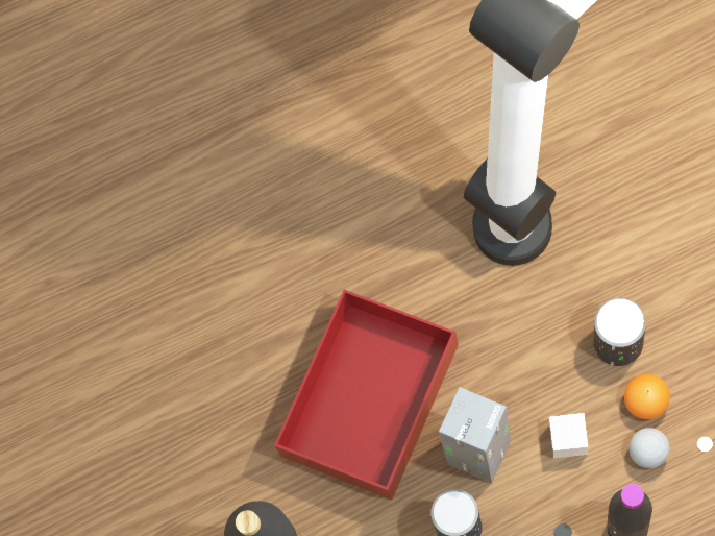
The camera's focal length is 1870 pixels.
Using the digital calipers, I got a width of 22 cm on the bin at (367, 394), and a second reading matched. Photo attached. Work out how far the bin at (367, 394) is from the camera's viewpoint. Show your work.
Physical size ≈ 22.0 cm (given)
Edge pixels: (309, 368), (427, 419)
Size in the image = sqrt((427 - 309)^2 + (419 - 368)^2) = 129 px
Depth = focal length * physical size / size in the image = 1870 * 22.0 / 129 = 318.9 cm
